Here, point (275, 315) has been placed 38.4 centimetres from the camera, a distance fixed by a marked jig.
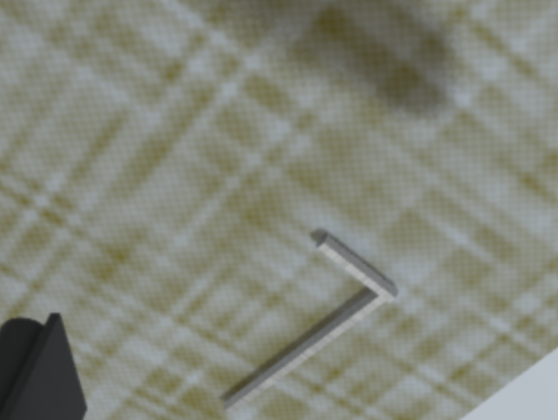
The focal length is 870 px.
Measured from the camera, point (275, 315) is 38.4 centimetres away.
